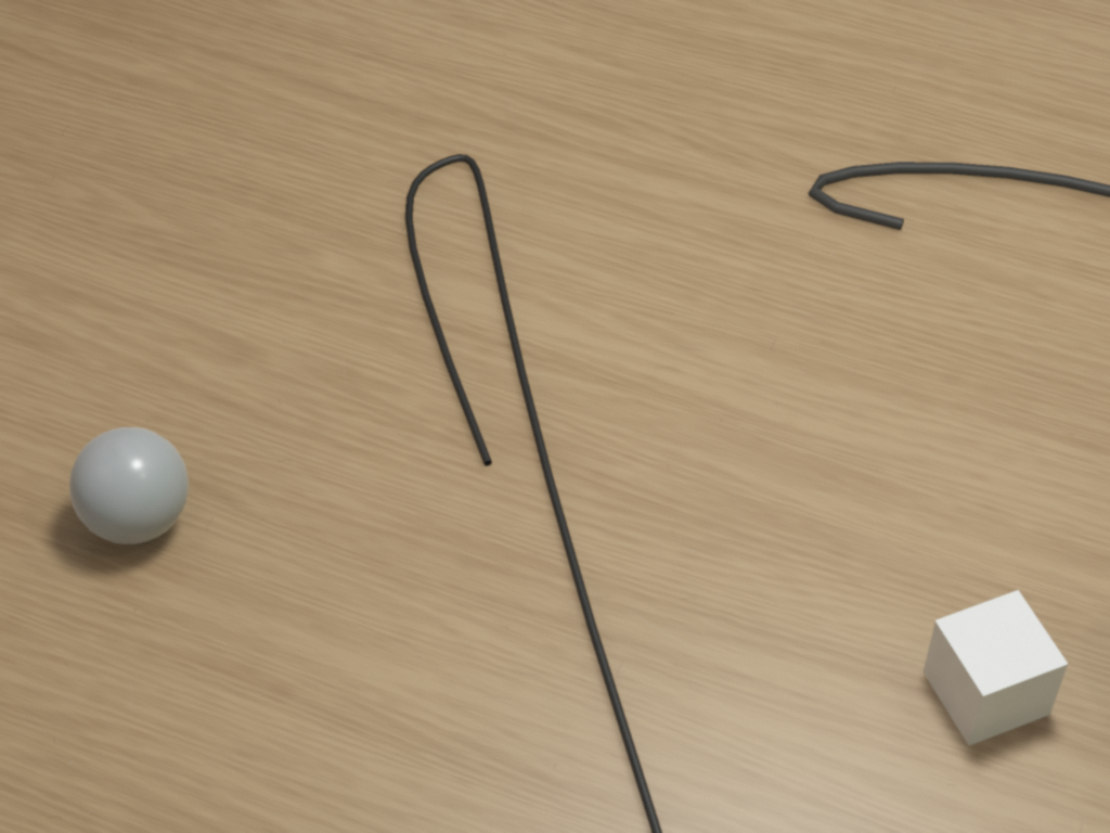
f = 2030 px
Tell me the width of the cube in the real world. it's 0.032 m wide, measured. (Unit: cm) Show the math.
Actual size = 3.2 cm (from the question)
No estimate is needed, so the answer is 3.2 cm.
